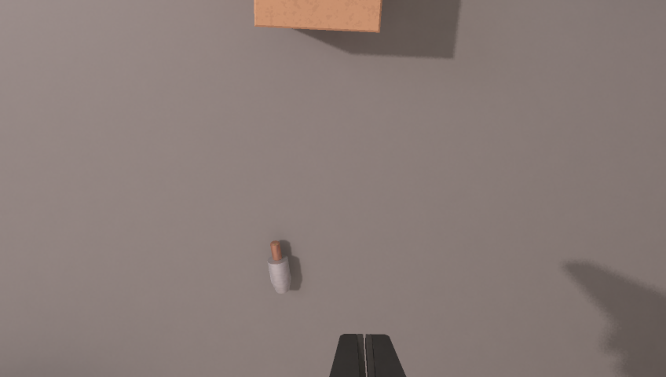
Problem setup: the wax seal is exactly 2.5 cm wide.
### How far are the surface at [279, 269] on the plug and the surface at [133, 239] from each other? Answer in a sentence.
In the real scene, the surface at [279, 269] on the plug and the surface at [133, 239] are separated by 8.5 cm, point to point.

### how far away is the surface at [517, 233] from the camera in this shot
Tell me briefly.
The depth of the surface at [517, 233] is 31.5 cm.

